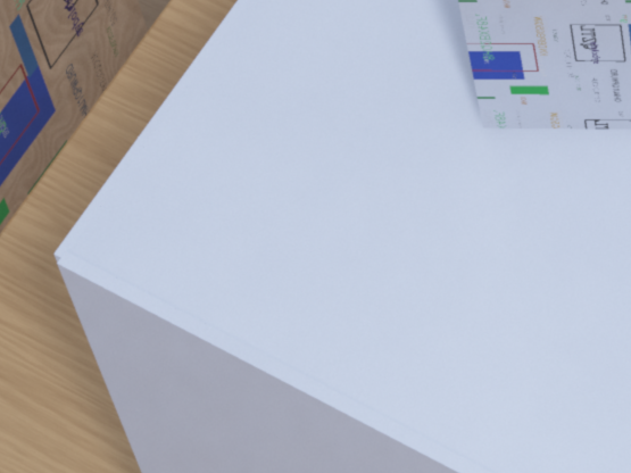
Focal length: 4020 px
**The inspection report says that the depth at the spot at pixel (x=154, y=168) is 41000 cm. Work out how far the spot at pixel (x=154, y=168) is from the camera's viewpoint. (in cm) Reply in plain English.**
I think there's been a mix-up: it looks like 148 cm, not 41000 cm.

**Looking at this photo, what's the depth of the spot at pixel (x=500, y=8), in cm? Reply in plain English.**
It's roughly 140 cm from the lens.

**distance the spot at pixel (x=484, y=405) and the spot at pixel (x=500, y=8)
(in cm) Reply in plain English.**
Just about 14 cm.

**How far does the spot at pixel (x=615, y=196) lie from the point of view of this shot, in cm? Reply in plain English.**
Estimated at 145 cm.

